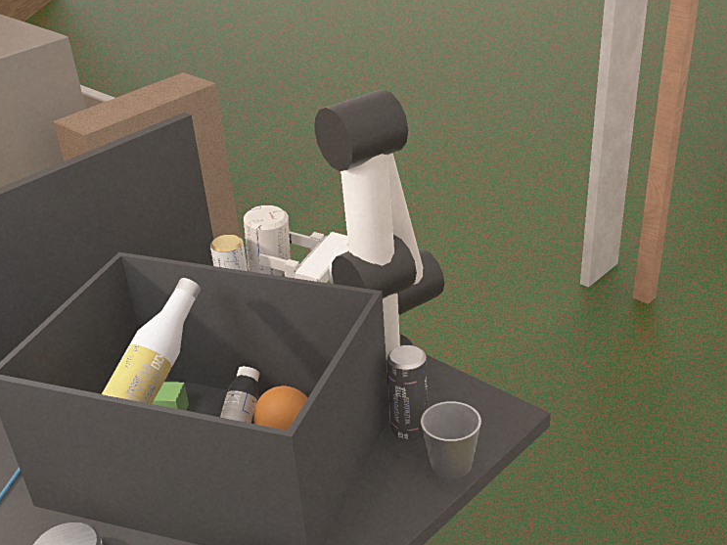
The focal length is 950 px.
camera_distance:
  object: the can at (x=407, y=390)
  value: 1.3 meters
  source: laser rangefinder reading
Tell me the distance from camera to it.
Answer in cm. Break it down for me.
Depth ≈ 130.0 cm (as stated)
No estimate is needed, so the answer is 130.0 cm.
